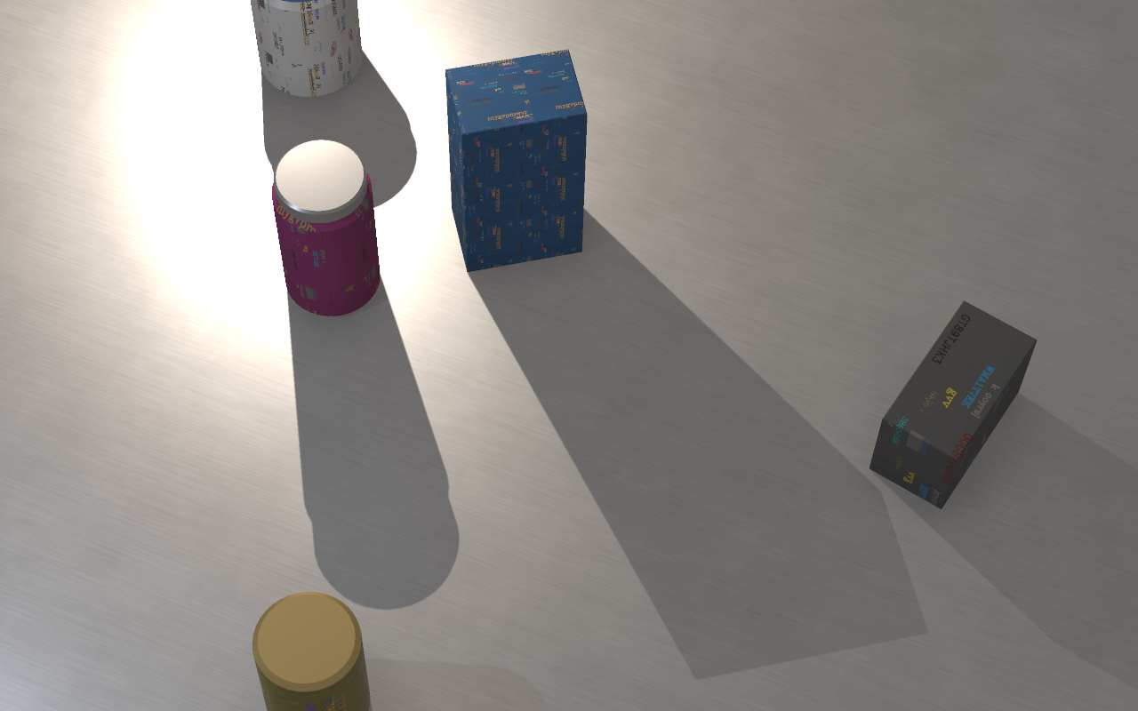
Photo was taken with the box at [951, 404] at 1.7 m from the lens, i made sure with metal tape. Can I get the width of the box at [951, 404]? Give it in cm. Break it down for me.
Depth = 170.0 cm (from the question)
Edges: (911, 377), (992, 430)
Size in pixels = sqrt((992 - 911)^2 + (430 - 377)^2) = 97 px
Focal length ≈ 2290 px
Real size = depth * size in pixels / focal length = 170.0 * 97 / 2290 = 7.2 cm
